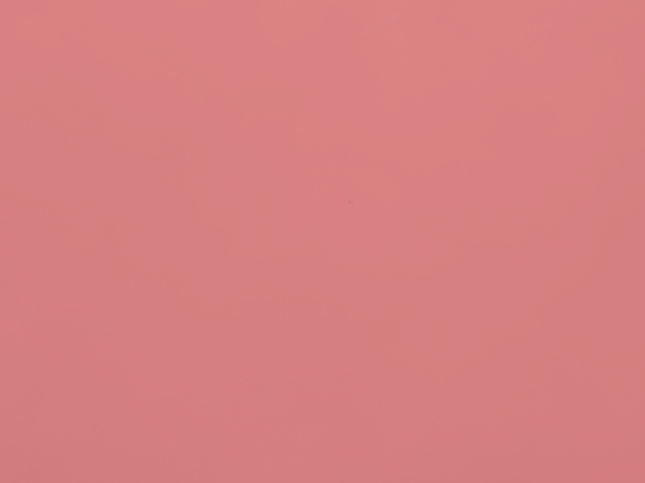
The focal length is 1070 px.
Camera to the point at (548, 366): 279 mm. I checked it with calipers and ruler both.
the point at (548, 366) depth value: 279 mm
